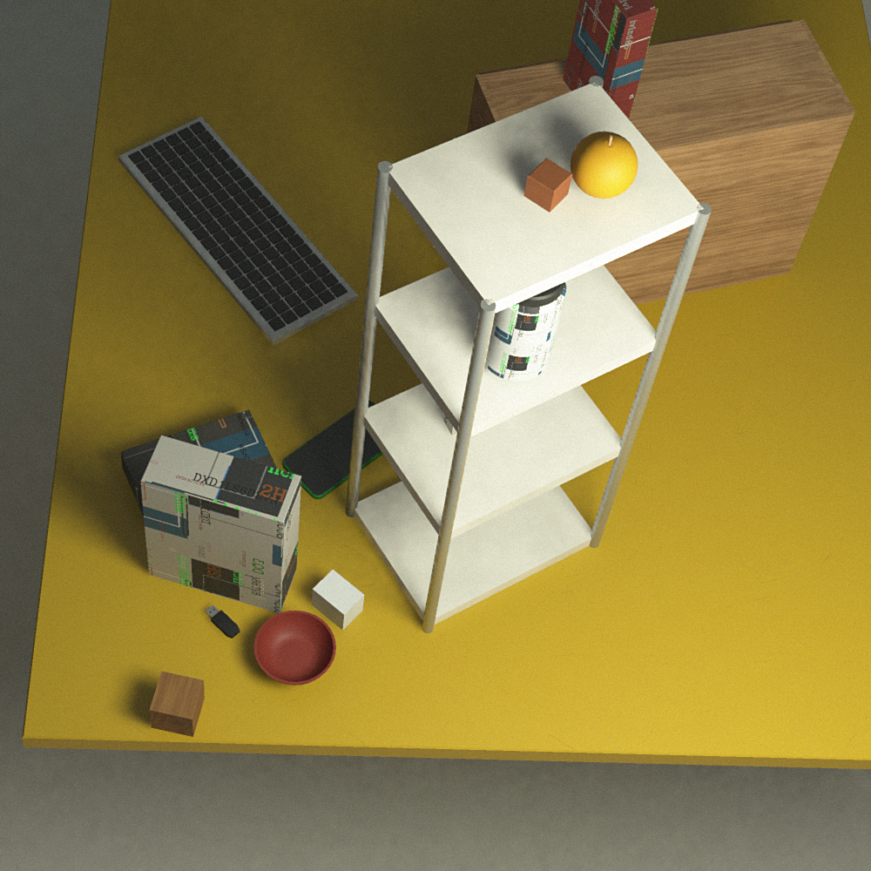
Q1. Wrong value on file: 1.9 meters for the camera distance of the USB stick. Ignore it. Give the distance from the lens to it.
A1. 2.07 meters

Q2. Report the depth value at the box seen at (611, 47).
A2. 2.02 meters

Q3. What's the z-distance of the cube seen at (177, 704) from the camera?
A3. 1.97 meters

